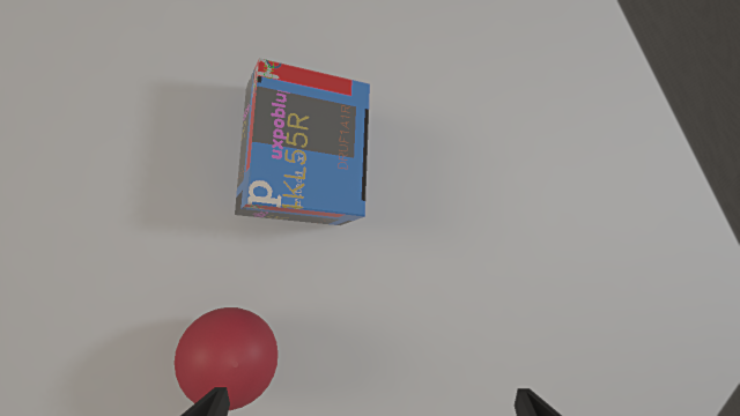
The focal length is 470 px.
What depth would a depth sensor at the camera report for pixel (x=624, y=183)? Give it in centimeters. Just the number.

36

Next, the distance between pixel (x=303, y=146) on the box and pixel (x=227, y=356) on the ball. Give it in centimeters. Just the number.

9.7

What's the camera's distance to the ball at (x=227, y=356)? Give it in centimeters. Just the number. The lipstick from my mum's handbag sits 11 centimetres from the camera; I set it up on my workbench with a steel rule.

18.5

